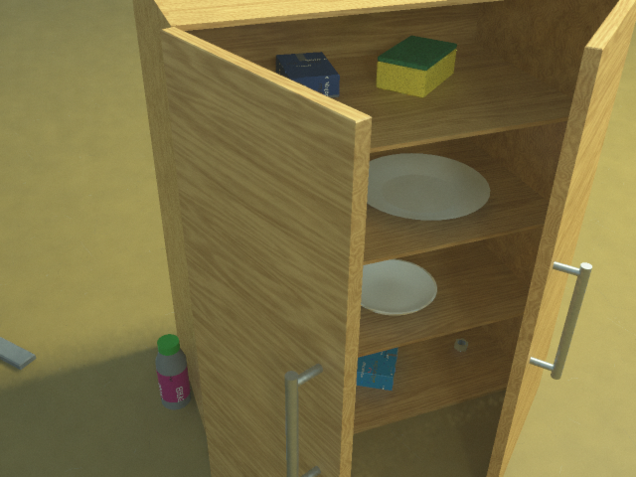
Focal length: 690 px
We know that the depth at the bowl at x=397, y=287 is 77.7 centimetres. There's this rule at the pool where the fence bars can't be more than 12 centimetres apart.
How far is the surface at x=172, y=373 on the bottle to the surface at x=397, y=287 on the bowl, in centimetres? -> 26.5 centimetres
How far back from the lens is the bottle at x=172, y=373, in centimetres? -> 75.1 centimetres
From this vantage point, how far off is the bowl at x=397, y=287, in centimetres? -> 77.7 centimetres
